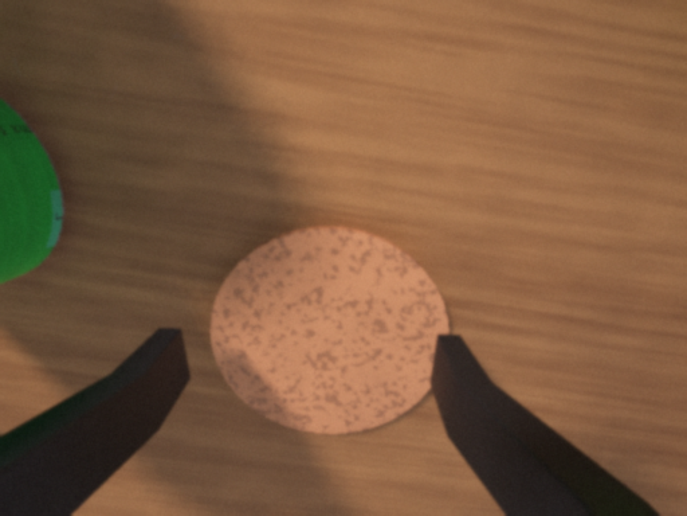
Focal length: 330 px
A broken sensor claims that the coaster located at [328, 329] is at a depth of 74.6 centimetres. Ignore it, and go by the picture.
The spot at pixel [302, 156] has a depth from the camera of 11.5 centimetres.
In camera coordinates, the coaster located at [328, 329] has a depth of 13.4 centimetres.
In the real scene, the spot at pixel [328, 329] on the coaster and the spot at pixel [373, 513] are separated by 11.8 centimetres, point to point.
